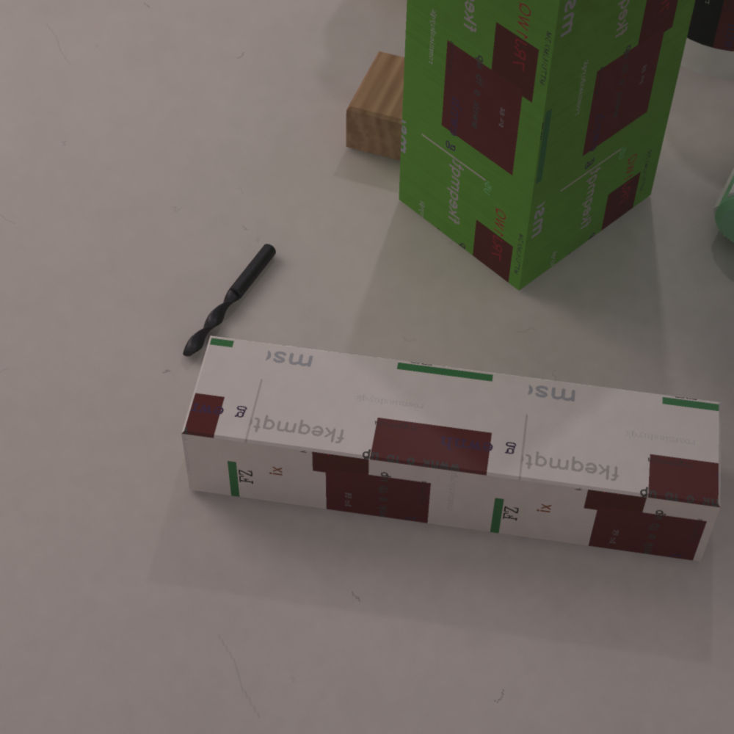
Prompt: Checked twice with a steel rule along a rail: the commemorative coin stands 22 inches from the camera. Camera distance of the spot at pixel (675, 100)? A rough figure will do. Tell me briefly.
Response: Roughly 24 inches.

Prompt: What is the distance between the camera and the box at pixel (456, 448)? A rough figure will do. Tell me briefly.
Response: Its depth is about 18 inches.

